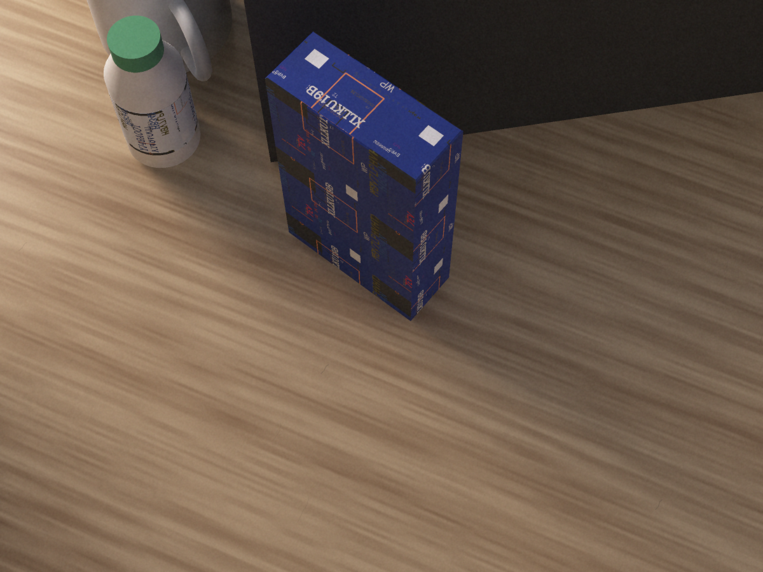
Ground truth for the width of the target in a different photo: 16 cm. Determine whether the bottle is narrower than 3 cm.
No.
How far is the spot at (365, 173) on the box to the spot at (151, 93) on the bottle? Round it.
17 cm.
